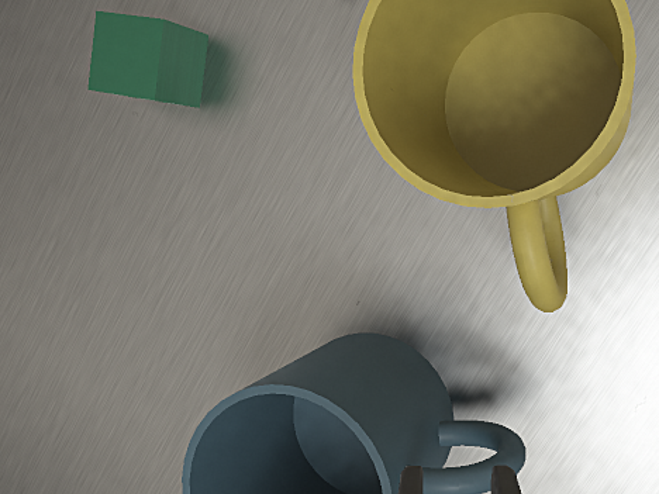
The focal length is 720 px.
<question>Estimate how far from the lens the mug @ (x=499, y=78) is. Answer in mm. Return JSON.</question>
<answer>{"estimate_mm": 283}</answer>
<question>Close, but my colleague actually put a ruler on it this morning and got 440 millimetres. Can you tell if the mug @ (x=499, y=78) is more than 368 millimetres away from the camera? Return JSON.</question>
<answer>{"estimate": true}</answer>
